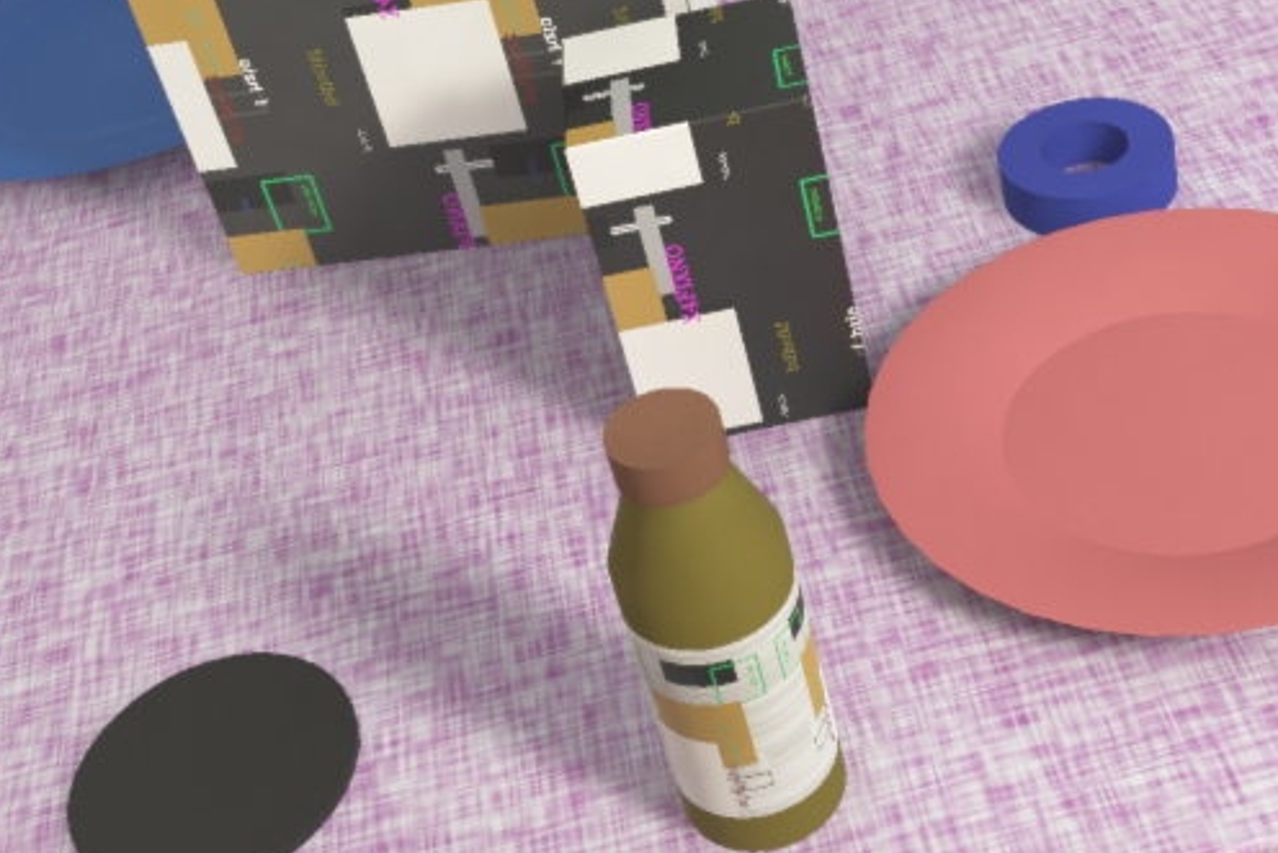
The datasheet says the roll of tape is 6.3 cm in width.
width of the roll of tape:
6.3 cm
